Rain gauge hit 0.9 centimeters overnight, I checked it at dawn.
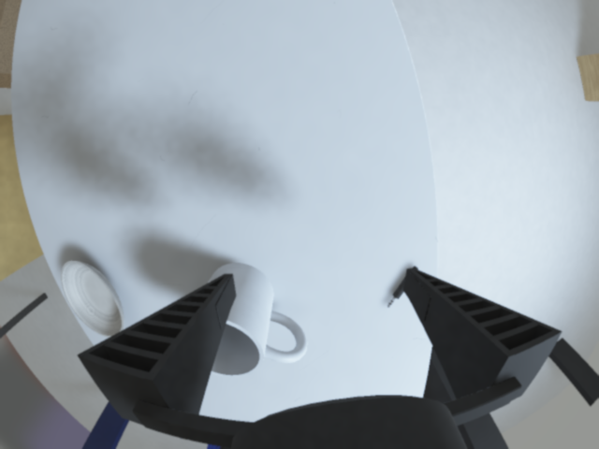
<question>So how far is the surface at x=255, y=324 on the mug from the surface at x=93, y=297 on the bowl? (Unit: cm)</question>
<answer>25.6</answer>
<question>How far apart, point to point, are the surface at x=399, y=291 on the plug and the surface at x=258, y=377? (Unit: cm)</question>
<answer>20.6</answer>
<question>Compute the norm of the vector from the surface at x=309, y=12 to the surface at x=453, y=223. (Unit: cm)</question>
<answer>104</answer>
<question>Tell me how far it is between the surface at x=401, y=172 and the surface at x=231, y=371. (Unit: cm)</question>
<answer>21.7</answer>
